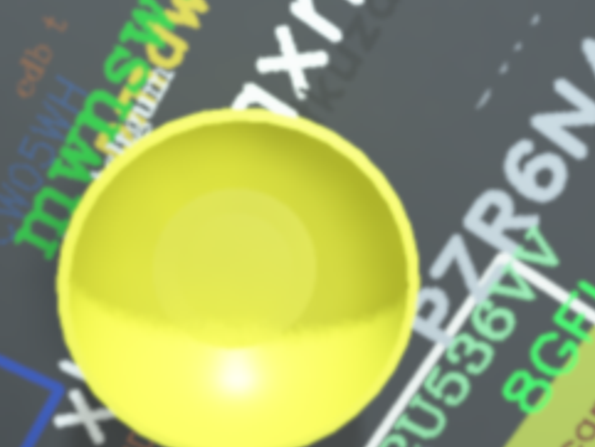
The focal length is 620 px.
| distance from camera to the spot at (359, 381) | 212 millimeters |
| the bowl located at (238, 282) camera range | 231 millimeters |
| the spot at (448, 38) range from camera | 235 millimeters |
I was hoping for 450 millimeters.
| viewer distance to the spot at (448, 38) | 235 millimeters |
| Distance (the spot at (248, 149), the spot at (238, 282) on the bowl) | 51 millimeters |
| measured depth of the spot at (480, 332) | 255 millimeters |
